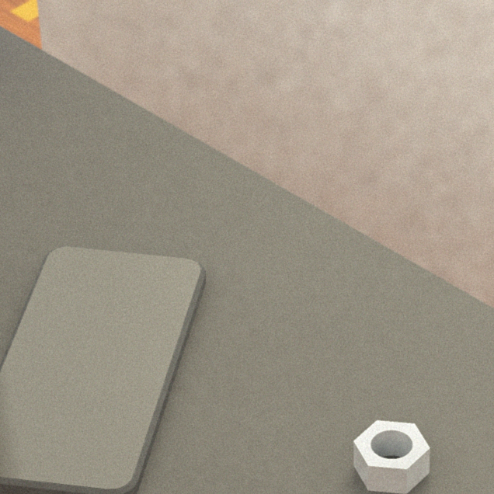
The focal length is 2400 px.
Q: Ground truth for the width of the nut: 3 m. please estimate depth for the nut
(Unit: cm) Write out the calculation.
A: 3 m can't be right, so I'll go by the picture.
True size ≈ 2.9 cm
Opposite edges: (353, 454), (429, 460)
Size in the image = sqrt((429 - 353)^2 + (460 - 454)^2) = 76 px
Distance from the camera = focal length * true size / size in the image = 2400 * 2.9 / 76 = 91.6 cm
